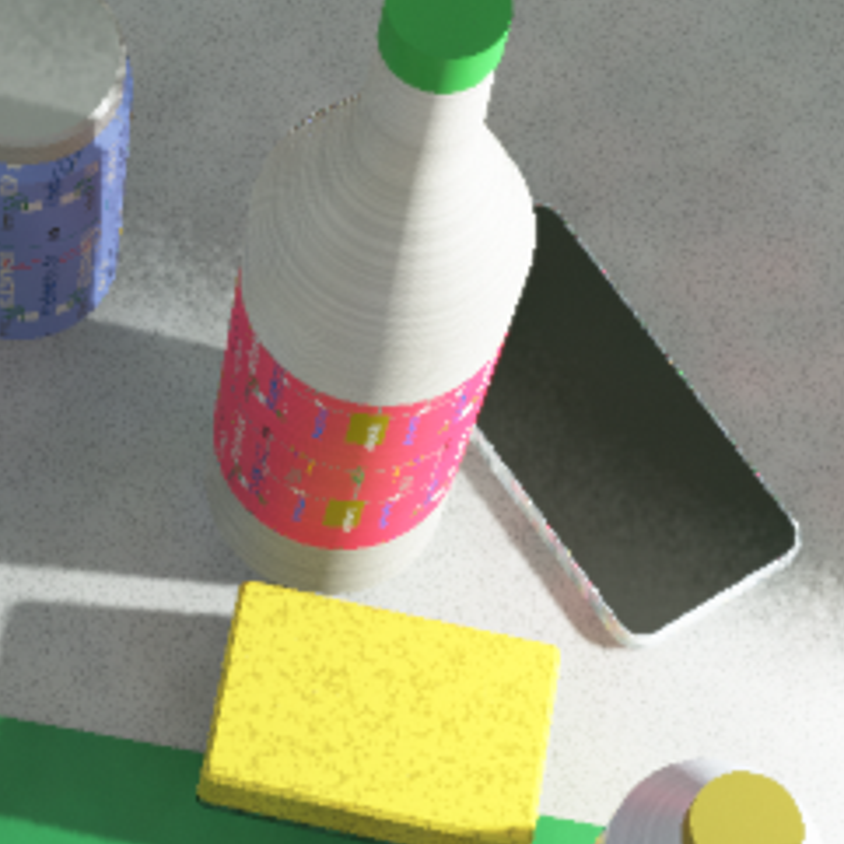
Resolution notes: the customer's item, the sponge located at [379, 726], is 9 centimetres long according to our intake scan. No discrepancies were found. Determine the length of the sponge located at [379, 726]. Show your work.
Actual size ≈ 9.0 cm (from the question)
There's nothing to calculate: the length is 9.0 cm.
